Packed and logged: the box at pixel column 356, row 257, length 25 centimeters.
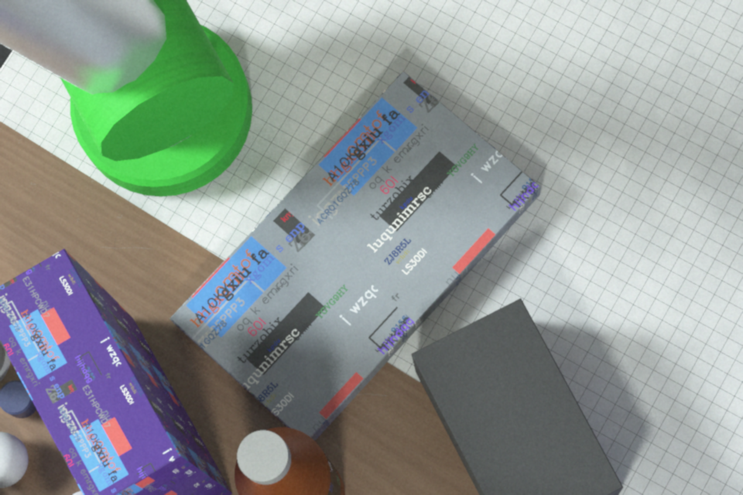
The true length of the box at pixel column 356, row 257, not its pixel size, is 25 centimeters.
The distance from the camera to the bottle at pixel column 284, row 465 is 103 centimeters.
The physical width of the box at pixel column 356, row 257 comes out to 14 centimeters.
